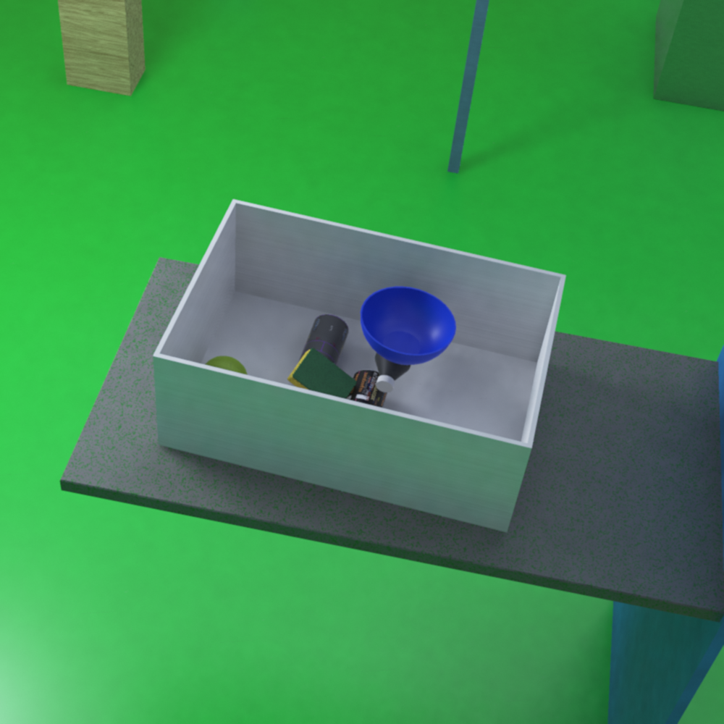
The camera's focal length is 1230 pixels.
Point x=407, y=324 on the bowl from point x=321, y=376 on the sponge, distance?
18 cm.

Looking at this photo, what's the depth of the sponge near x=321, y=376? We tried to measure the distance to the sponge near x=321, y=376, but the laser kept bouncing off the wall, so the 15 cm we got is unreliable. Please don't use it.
208 cm.

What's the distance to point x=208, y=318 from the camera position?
217 cm.

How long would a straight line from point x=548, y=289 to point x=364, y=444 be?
46 cm.

